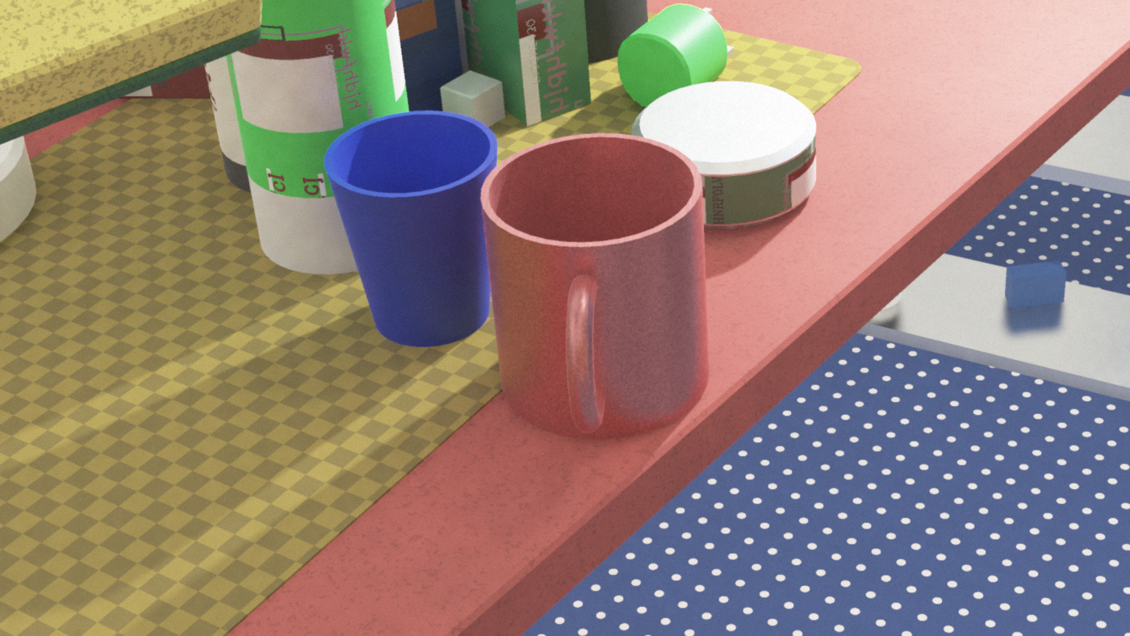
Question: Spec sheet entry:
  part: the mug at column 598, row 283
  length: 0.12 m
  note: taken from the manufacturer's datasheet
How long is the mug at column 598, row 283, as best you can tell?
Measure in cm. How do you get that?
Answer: True span = 12.0 cm, as given
There's nothing to calculate: the length is 12.0 cm.
